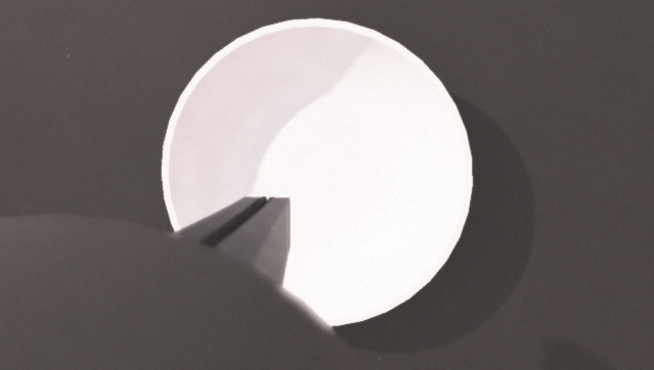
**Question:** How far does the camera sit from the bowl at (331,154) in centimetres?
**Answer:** 27.1 cm

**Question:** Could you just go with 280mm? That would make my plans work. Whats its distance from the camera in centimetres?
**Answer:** 27.1 cm

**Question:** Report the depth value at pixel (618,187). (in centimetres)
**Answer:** 26.3 cm

